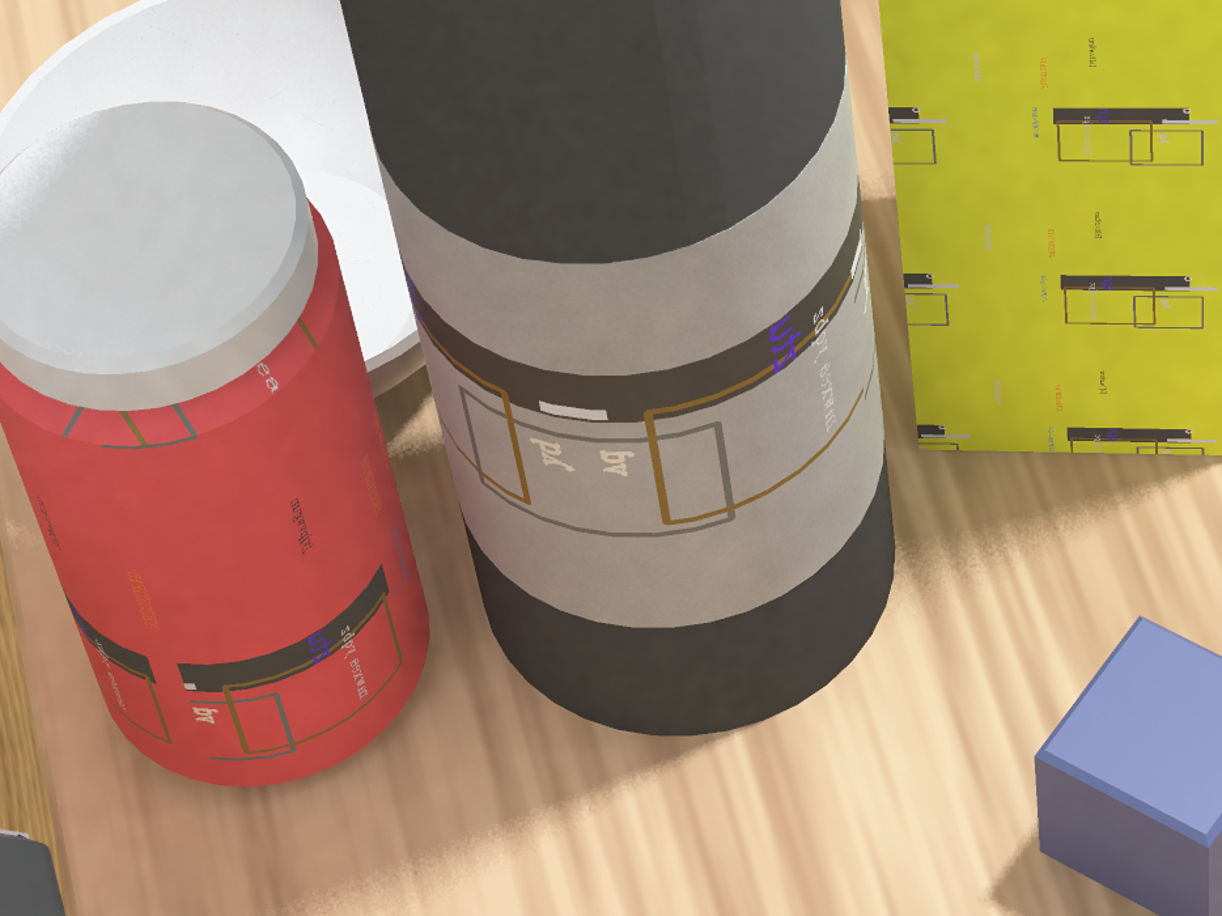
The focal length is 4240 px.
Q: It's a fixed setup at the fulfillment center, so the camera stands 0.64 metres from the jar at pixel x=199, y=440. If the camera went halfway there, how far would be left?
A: That comes to 0.32 metres.
